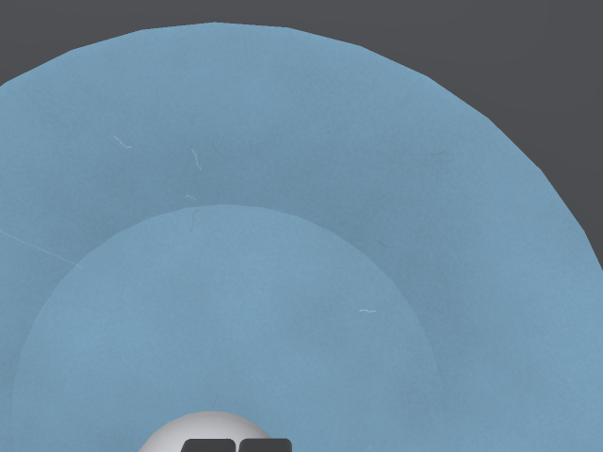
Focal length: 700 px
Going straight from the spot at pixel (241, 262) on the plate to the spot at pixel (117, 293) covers 0.034 m.
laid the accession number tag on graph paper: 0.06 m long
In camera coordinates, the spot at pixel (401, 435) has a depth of 0.183 m.
